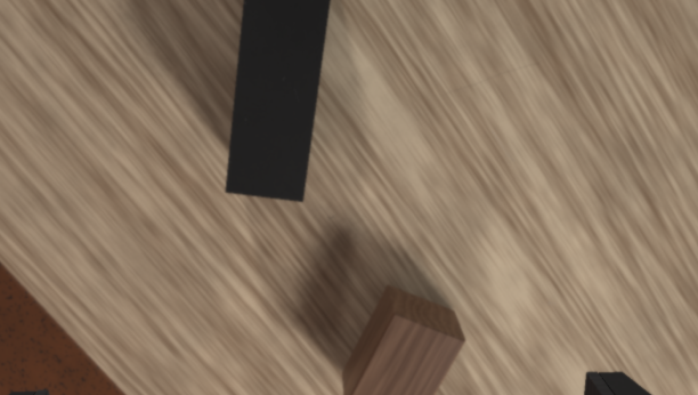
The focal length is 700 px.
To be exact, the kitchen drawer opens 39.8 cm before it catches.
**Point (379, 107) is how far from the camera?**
41.8 cm

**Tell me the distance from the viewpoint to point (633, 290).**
46.8 cm

